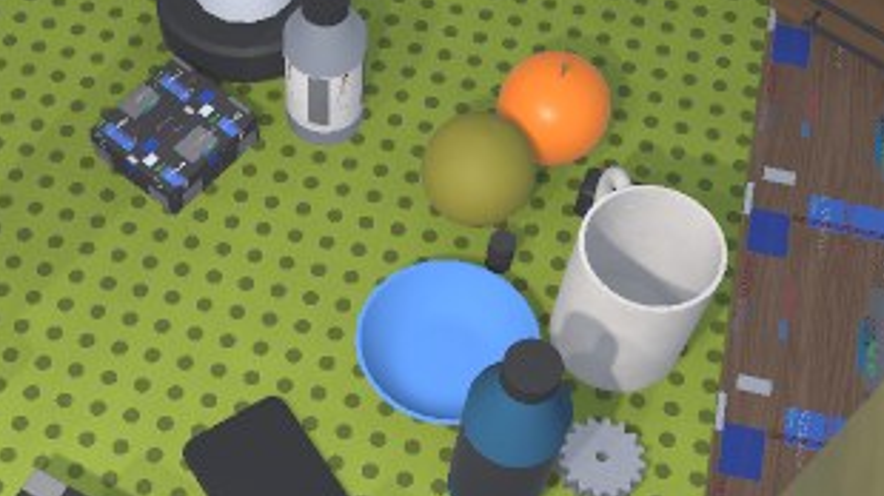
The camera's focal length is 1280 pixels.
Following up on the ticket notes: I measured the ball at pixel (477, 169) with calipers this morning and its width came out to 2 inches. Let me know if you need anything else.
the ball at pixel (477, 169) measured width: 2 inches
